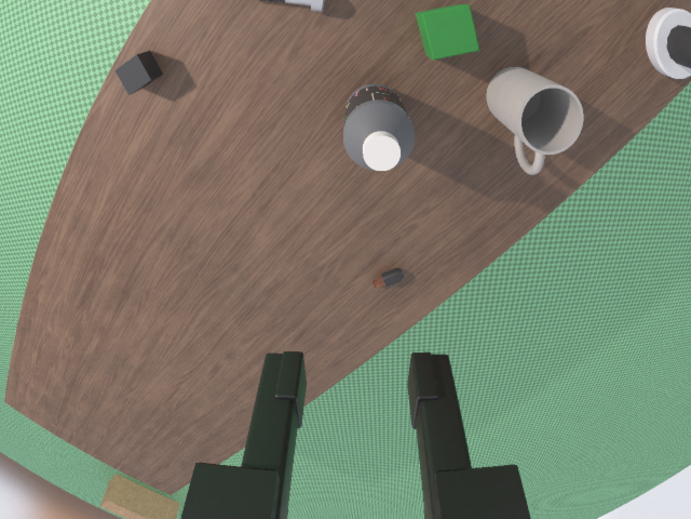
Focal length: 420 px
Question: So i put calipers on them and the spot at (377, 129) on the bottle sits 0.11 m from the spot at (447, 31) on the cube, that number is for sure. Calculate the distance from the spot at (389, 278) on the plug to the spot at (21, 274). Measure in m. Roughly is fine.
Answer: Straight line: 1.65 m.

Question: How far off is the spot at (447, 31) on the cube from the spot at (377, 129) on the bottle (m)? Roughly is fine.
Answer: It comes to 0.11 m.

